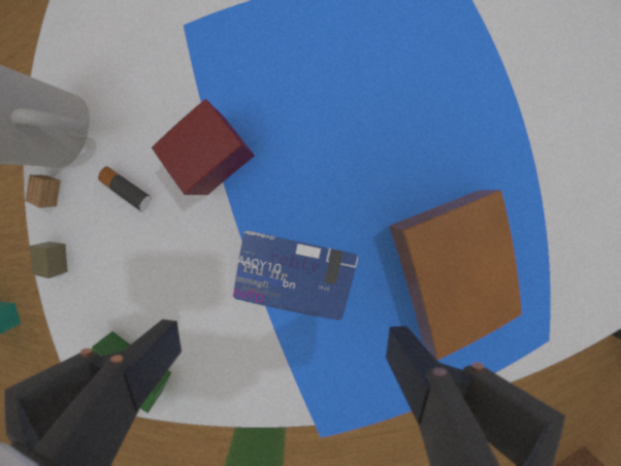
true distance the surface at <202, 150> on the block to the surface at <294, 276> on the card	11 cm
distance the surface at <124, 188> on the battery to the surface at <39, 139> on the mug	8.4 cm
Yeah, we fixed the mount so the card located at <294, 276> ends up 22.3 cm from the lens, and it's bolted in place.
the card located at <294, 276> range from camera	22.3 cm
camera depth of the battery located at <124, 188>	19.8 cm
